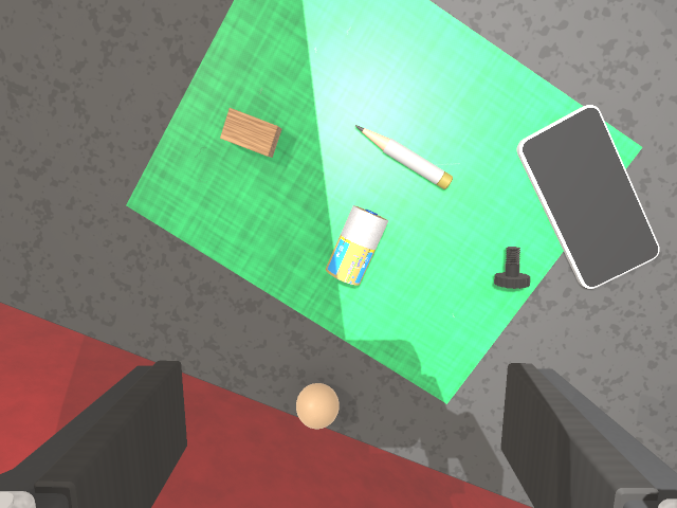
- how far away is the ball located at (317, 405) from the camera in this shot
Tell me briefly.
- That's 0.361 meters.
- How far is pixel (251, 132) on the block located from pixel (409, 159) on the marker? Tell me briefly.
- That's roughly 0.133 meters.
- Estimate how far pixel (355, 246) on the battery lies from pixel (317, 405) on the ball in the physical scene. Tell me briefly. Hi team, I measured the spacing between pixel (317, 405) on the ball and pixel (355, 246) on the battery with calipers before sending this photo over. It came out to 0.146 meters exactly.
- That's given as 0.146 meters.
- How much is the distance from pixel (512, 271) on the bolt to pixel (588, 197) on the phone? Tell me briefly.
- It comes to 0.089 meters.
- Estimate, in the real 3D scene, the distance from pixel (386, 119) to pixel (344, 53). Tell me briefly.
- It comes to 0.064 meters.
